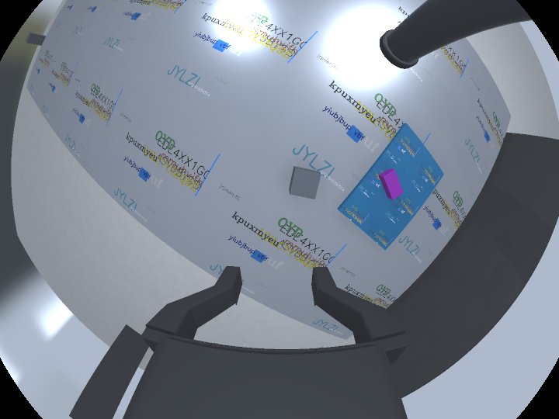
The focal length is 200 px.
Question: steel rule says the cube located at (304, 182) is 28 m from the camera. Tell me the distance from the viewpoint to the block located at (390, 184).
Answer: The depth is 0.318 m.

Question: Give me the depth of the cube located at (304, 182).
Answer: That 28 m doesn't fit this picture. I'd estimate 0.311 m.

